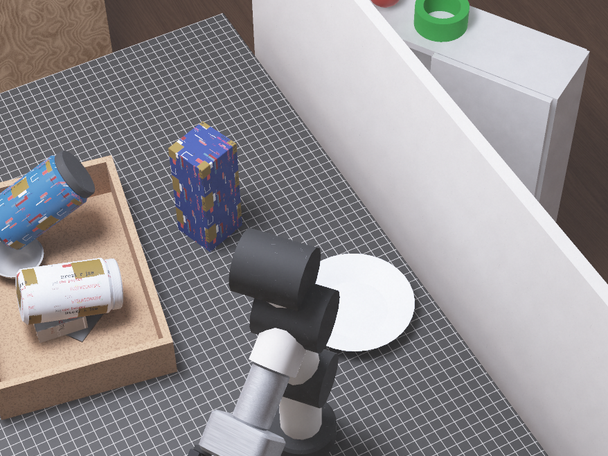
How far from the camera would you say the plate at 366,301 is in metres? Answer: Roughly 2.14 metres.
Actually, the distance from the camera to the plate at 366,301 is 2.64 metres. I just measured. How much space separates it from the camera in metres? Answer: The depth is 2.64 metres.
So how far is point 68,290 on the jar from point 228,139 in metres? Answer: It comes to 0.4 metres.
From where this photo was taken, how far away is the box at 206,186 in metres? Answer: Depth: 2.58 metres.
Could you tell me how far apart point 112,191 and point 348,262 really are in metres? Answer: I get 0.49 metres.
